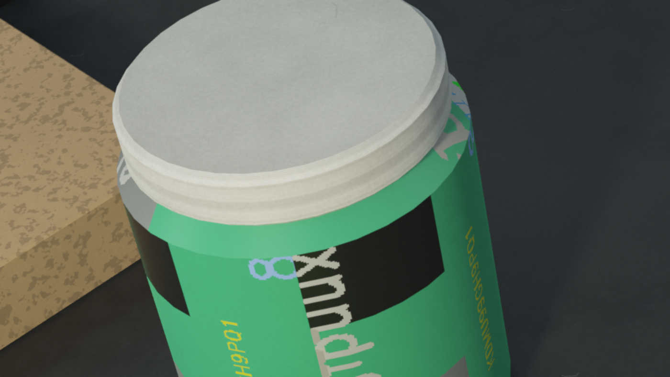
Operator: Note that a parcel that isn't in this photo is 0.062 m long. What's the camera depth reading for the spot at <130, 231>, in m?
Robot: 0.554 m or so.
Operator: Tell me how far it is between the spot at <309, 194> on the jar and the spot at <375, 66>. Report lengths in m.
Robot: Estimated: 0.039 m.
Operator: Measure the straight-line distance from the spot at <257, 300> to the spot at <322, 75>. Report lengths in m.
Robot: About 0.054 m, straight-line.
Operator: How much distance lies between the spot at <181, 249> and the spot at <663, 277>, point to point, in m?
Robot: About 0.158 m apart.
